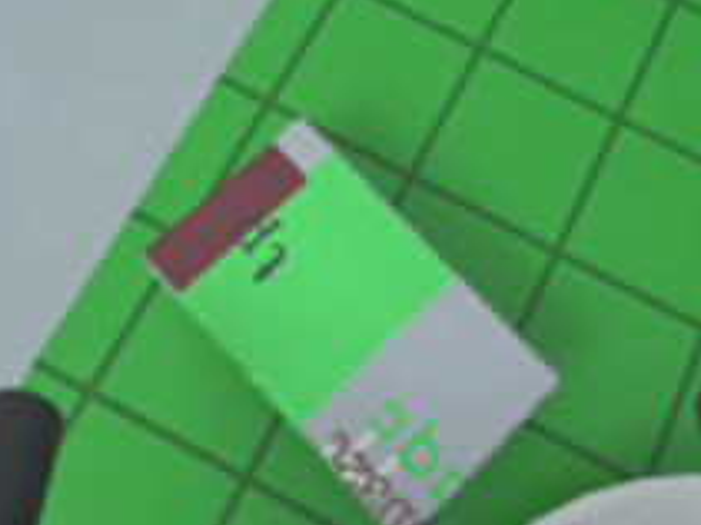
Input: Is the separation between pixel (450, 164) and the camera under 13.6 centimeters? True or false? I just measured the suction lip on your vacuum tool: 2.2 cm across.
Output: false
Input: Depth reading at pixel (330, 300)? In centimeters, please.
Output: Roughly 18.3 centimeters from the viewpoint.
